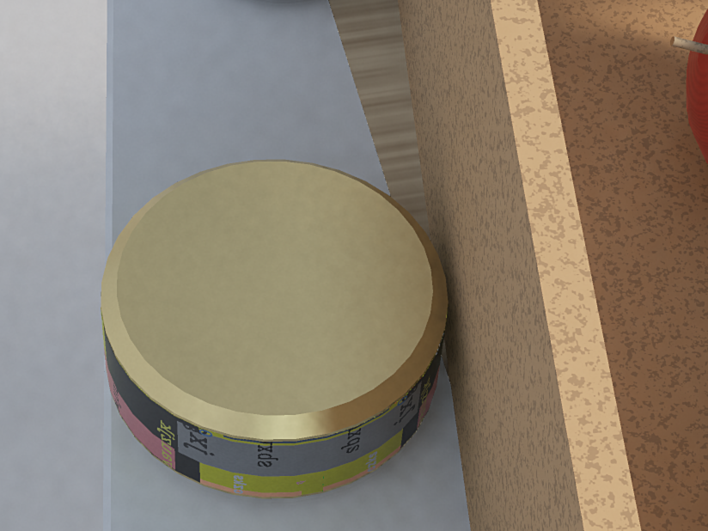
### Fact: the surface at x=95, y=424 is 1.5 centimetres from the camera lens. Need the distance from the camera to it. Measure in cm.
It looks closer to 121.6 centimetres, so I'd double-check that 1.5 centimetres.

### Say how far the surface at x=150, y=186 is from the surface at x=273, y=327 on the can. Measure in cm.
roughly 8.6 centimetres

